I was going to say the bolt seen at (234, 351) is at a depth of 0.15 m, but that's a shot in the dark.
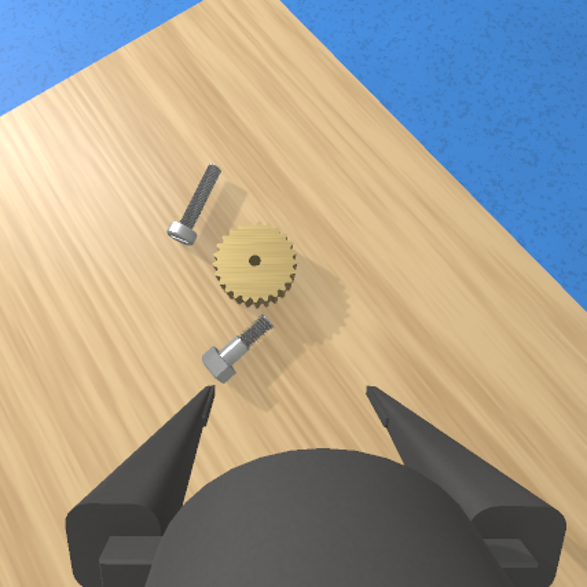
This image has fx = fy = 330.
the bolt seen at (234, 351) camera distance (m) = 0.192
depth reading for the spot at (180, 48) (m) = 0.253
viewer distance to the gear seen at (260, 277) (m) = 0.195
